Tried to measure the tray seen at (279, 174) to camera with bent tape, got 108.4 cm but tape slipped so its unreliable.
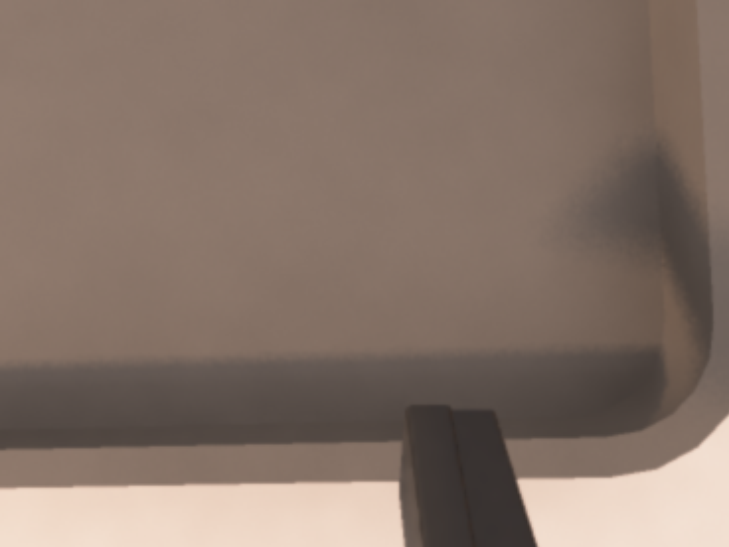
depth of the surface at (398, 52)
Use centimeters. 17.8 cm
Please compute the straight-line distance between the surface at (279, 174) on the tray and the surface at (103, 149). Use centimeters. 3.7 cm
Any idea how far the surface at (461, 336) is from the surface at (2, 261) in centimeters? 9.6 cm
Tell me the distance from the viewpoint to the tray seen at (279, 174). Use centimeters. 17.8 cm
